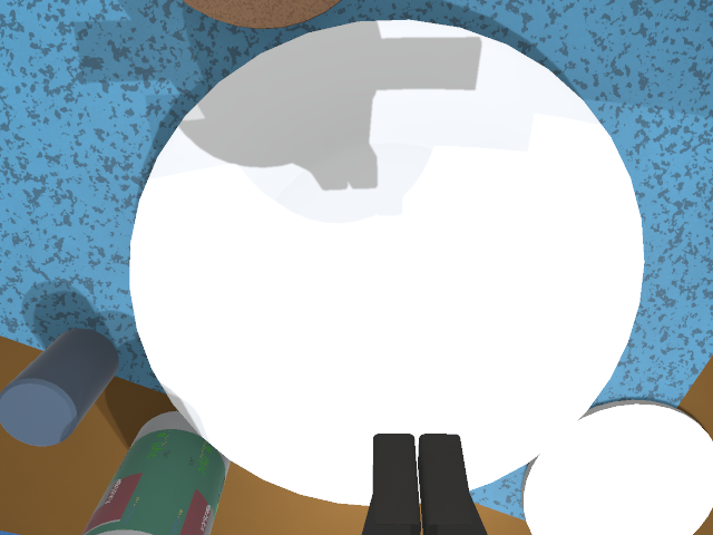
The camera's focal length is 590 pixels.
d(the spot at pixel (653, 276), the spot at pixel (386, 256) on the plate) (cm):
12.2
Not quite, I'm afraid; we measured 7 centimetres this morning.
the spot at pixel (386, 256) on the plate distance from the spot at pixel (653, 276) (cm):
7
